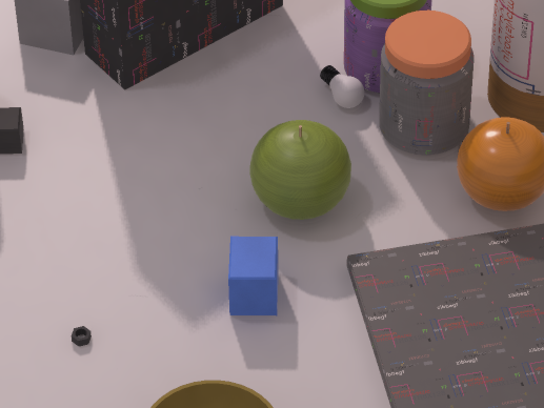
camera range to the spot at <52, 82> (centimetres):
187
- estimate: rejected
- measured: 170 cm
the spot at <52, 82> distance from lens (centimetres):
170
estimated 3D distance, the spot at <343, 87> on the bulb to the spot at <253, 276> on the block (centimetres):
21
